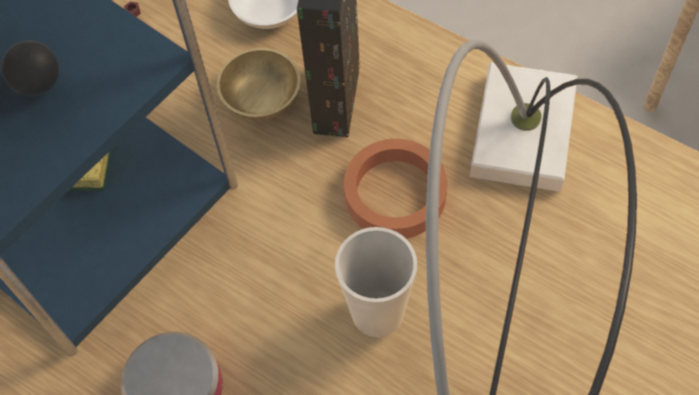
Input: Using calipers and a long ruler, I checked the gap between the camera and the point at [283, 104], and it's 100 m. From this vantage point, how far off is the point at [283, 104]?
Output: I think there's been a mix-up: it looks like 100.4cm, not 100 m.
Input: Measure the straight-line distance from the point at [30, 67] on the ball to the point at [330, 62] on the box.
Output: 26.8cm
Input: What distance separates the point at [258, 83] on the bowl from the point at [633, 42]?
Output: 139.2cm
